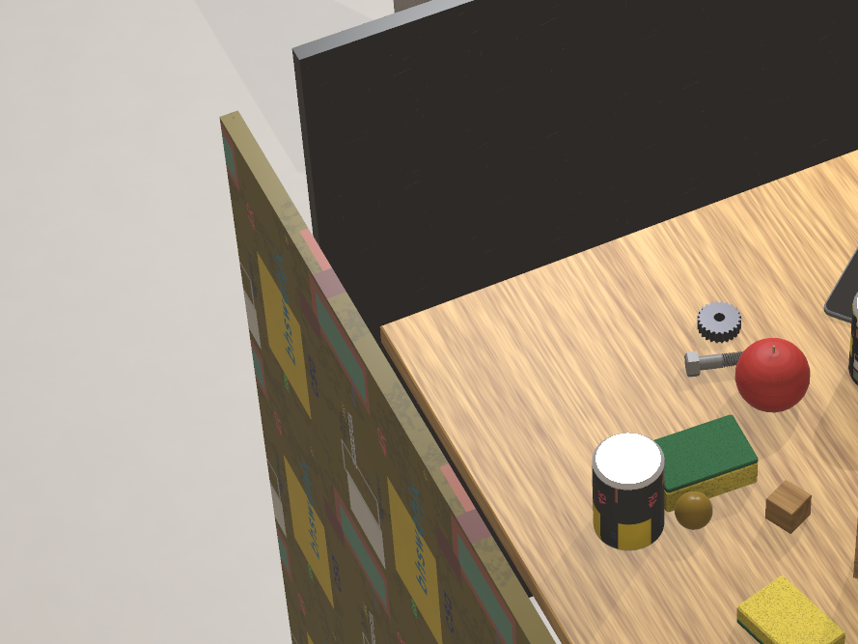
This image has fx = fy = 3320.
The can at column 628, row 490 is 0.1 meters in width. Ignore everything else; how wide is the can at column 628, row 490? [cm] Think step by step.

Real size = 10.0 cm, as given
There's nothing to calculate: the width is 10.0 cm.
